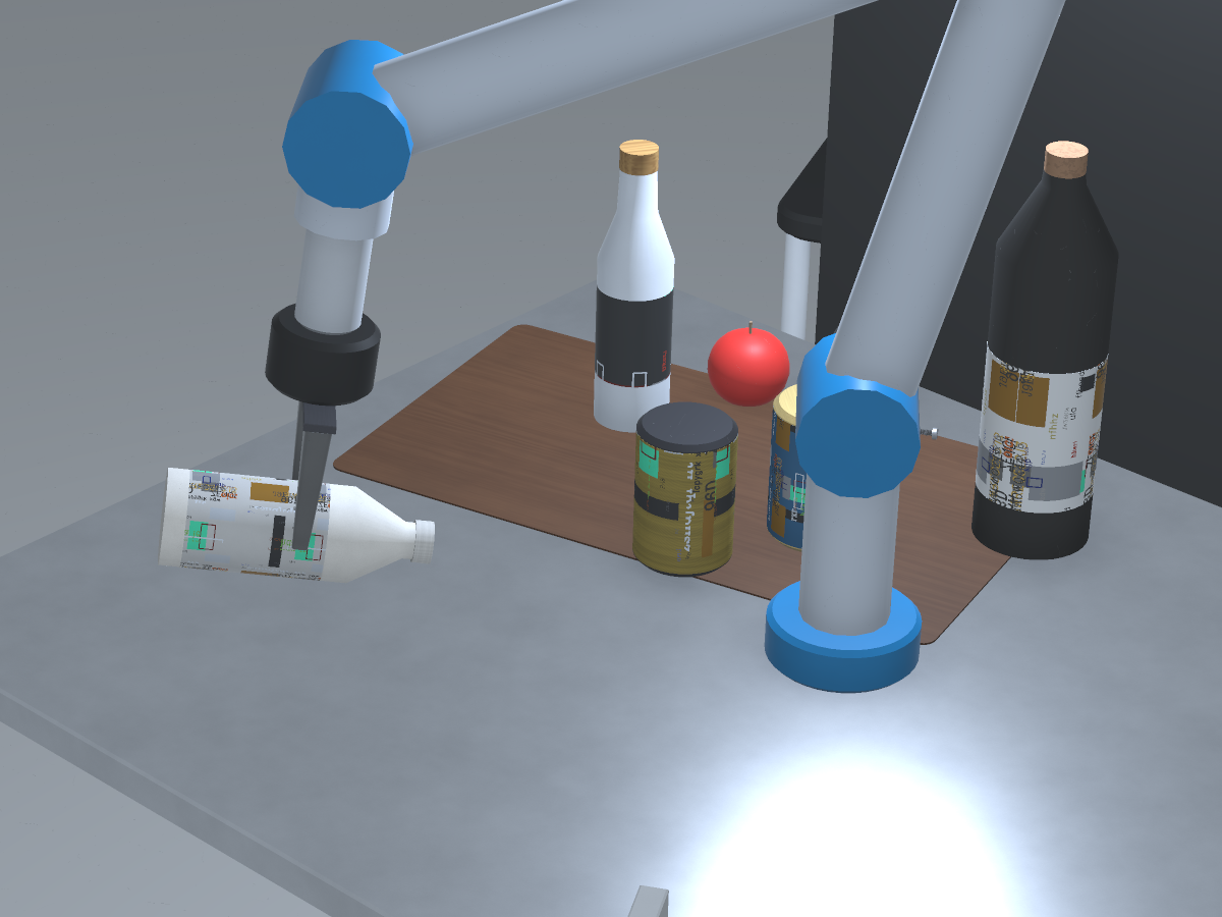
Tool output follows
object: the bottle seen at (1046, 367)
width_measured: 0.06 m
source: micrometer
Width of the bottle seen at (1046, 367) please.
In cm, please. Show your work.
True size = 6.0 cm (as stated)
No estimate is needed, so the answer is 6.0 cm.
